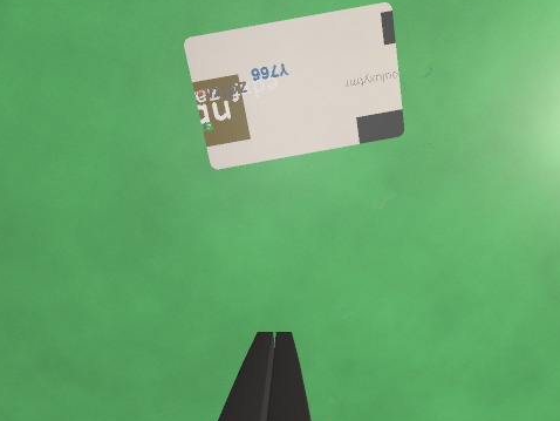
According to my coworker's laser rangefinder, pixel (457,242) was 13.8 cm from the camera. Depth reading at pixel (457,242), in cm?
13.8 cm
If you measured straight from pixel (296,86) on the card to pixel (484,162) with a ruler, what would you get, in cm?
6.6 cm
